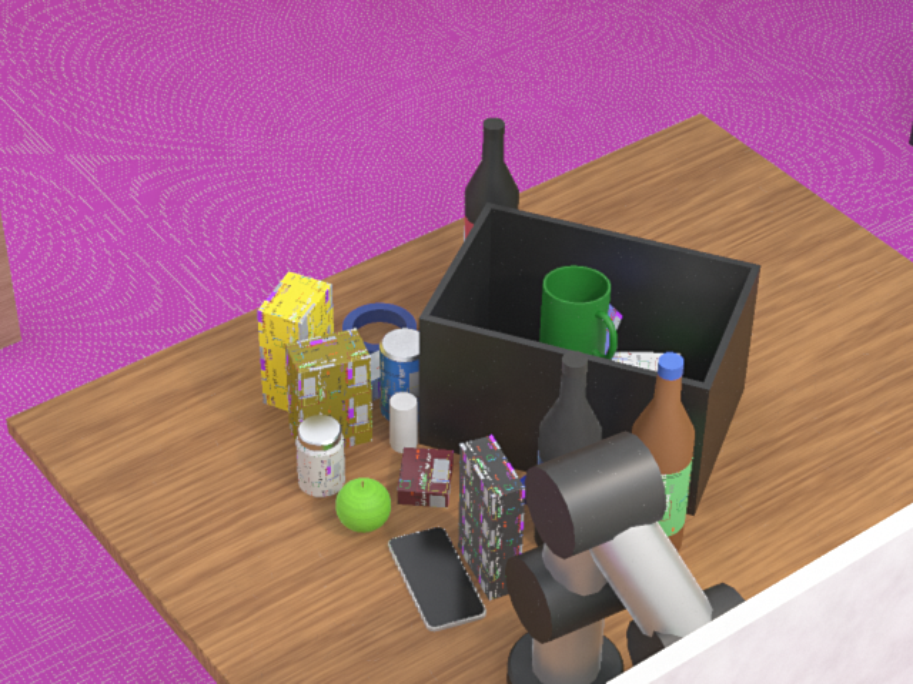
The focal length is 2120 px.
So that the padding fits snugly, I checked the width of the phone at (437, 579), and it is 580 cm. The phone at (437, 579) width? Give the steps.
580 cm can't be right, so I'll go by the picture.
Depth: about 263.0 cm
Endpoints: (410, 592), (462, 565)
Span in the image = sqrt((462 - 410)^2 + (592 - 565)^2) = 59 px
Real span = depth * span in the image / focal length = 263.0 * 59 / 2120 = 7.3 cm
